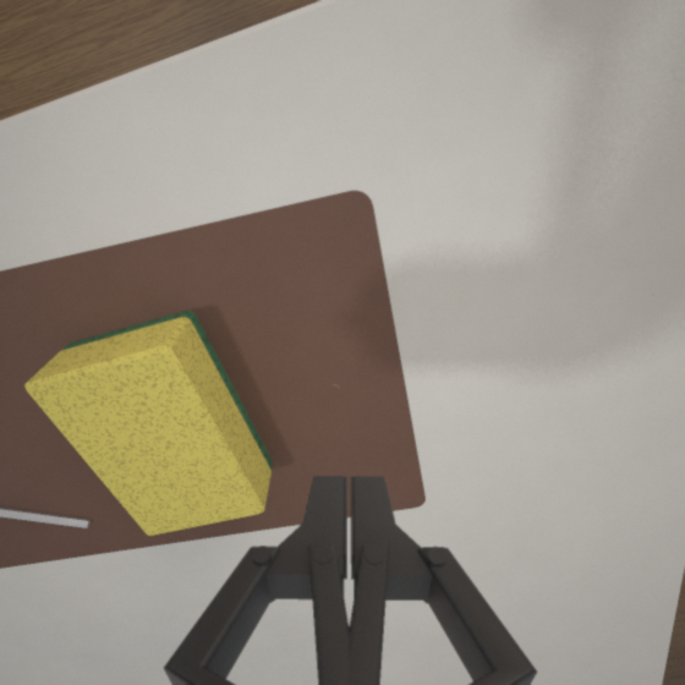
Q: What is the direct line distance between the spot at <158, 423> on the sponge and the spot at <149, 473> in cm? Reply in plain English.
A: The spot at <158, 423> on the sponge and the spot at <149, 473> are 3.5 centimeters apart.
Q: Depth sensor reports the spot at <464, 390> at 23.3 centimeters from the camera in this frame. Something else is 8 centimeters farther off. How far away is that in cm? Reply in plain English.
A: It works out to 31.3 centimeters.
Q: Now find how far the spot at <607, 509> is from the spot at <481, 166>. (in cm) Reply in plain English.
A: Measured in 3D, the distance from the spot at <481, 166> to the spot at <607, 509> is 24.3 centimeters.
